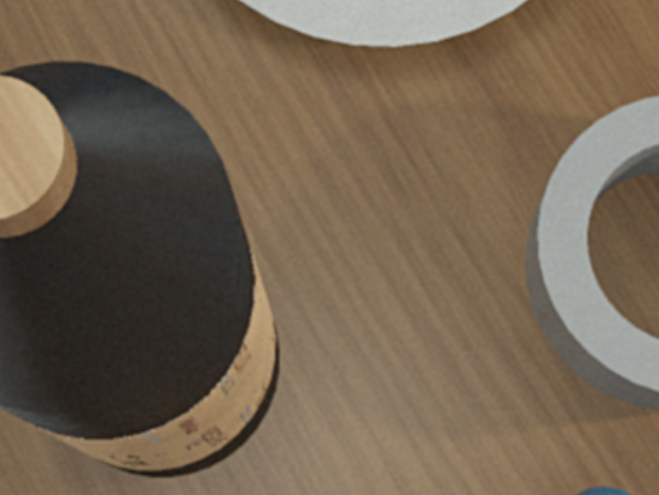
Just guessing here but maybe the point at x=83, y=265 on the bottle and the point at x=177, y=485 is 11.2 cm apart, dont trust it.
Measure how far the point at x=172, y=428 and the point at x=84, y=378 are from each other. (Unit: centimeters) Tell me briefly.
10 cm or so.
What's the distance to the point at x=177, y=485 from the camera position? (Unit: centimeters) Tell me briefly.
62.6 cm, roughly.
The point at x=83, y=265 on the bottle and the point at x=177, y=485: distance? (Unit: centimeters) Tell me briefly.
About 27.6 cm, straight-line.
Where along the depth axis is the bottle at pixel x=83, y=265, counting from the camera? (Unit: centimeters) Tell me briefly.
36.3 cm or so.
